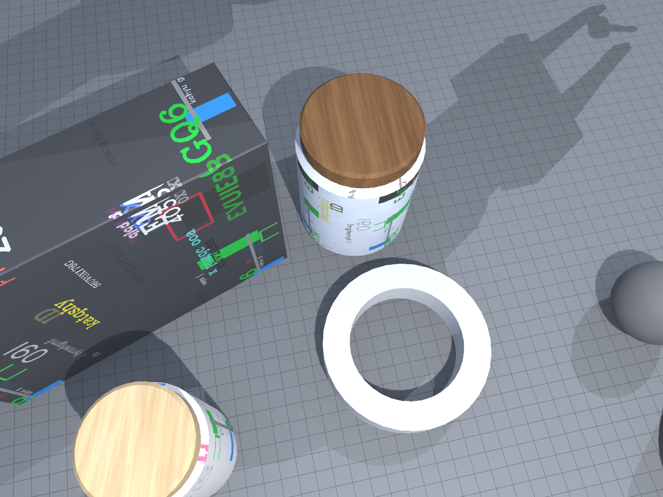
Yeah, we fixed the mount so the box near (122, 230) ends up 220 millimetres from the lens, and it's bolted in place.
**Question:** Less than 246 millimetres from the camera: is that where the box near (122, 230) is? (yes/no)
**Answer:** yes

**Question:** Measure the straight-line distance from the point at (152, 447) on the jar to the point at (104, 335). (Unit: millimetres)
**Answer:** Straight line: 107 millimetres.

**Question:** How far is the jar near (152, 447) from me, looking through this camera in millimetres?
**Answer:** 207 millimetres.

